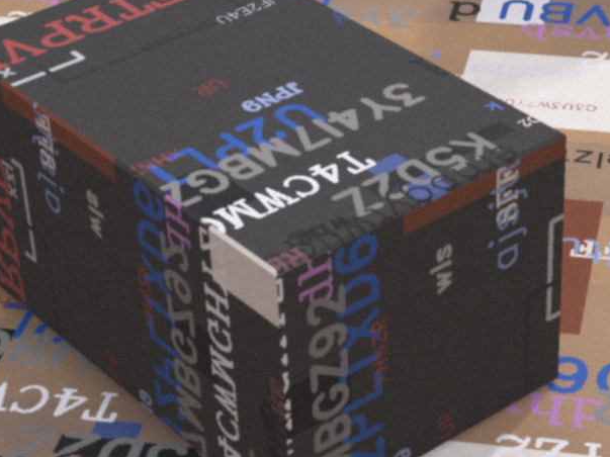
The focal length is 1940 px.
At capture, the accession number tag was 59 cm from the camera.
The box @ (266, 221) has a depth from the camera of 40 cm.
